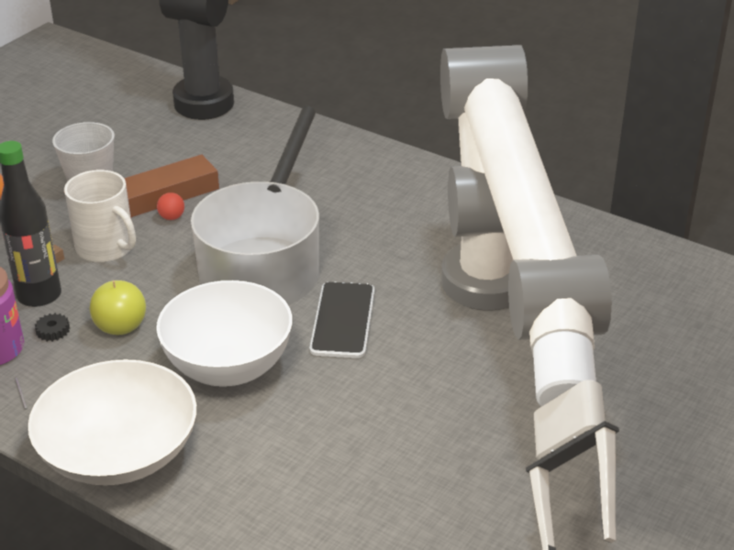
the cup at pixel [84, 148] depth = 6.3 feet
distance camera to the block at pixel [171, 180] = 6.2 feet
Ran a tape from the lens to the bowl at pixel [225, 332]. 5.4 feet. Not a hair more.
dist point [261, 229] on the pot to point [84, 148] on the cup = 1.1 feet
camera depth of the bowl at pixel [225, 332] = 5.4 feet
